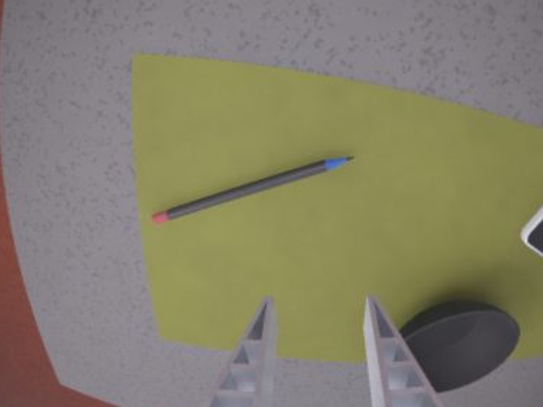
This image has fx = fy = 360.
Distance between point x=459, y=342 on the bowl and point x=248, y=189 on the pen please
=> 24.6 cm
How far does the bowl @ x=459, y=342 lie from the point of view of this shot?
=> 29.1 cm
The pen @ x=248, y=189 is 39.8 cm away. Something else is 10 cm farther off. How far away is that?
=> 49.8 cm
